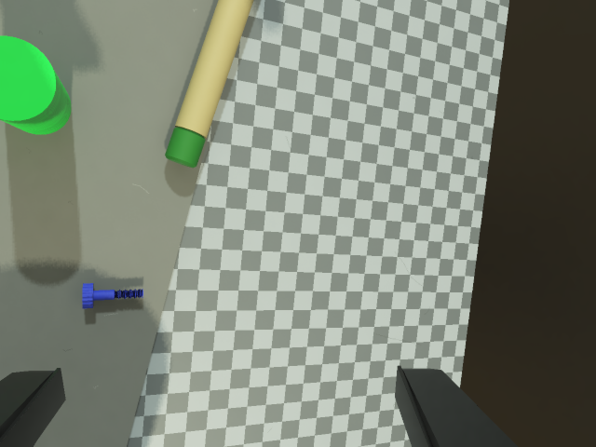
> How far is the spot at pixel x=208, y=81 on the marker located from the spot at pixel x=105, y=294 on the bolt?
approx. 9.2 cm
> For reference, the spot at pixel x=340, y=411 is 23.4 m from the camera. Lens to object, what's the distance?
Roughly 23.4 cm. The 23.4 m figure must have the wrong number or unit.
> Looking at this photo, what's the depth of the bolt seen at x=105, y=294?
approx. 17.7 cm
